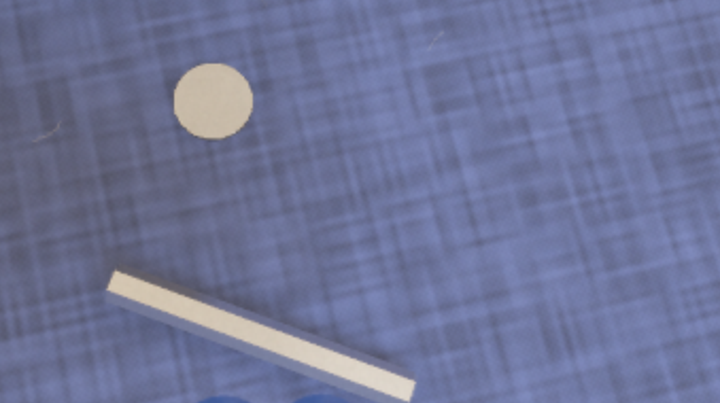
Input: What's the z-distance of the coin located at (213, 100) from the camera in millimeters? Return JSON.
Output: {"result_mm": 253}
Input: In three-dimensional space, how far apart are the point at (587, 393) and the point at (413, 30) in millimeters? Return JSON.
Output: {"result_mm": 100}
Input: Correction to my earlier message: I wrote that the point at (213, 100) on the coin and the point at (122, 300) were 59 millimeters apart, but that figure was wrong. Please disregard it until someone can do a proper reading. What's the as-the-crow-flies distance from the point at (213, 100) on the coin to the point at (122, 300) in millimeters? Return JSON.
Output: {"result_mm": 54}
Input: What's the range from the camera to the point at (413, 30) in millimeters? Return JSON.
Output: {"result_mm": 265}
